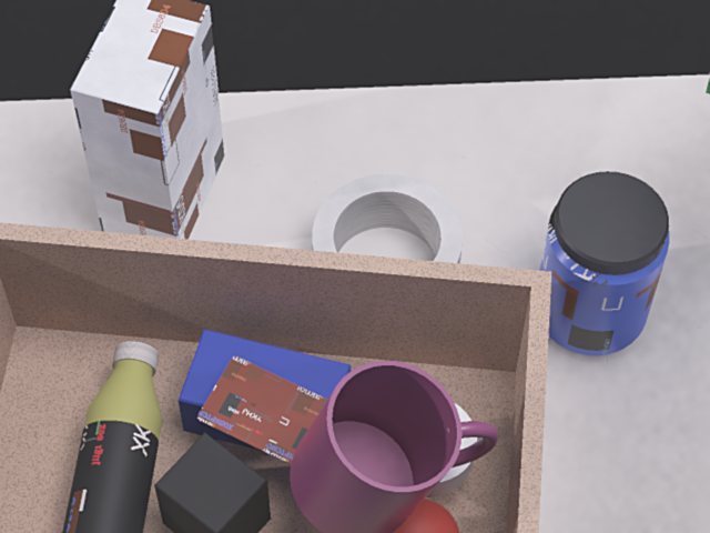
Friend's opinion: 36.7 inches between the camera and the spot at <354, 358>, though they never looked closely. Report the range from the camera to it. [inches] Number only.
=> 47.8
